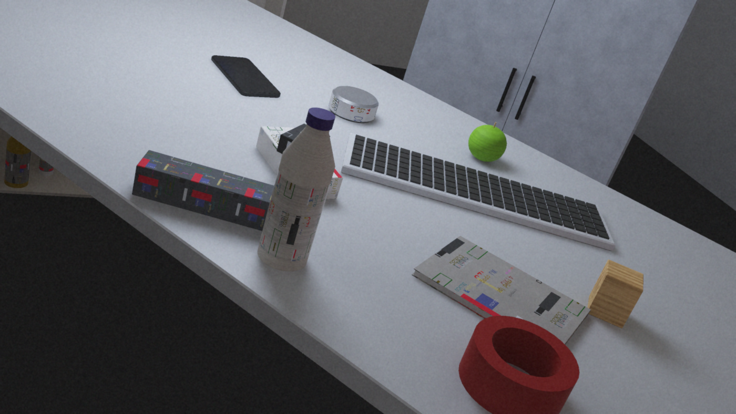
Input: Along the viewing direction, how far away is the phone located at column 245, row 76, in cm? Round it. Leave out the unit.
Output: 135
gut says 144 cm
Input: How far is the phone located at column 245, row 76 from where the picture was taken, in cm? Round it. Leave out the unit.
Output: 135
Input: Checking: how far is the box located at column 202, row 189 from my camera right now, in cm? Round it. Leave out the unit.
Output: 92
